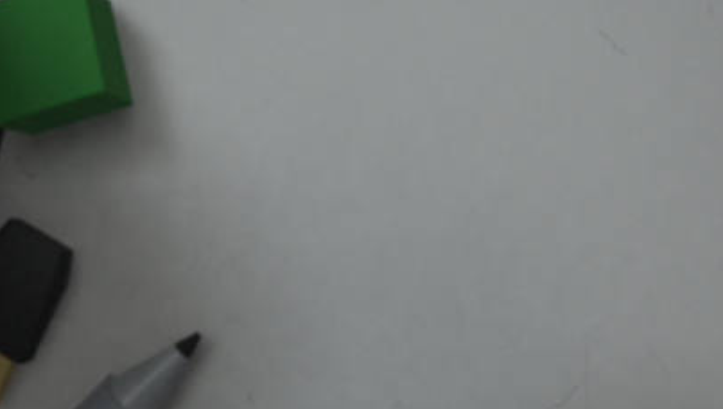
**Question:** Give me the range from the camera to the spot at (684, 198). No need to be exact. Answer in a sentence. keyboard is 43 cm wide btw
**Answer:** Along the camera's viewing axis, the spot at (684, 198) is 15 cm out.

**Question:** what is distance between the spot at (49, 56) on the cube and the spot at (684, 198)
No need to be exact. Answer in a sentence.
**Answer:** A straight line from the spot at (49, 56) on the cube to the spot at (684, 198) would be 12 cm long.

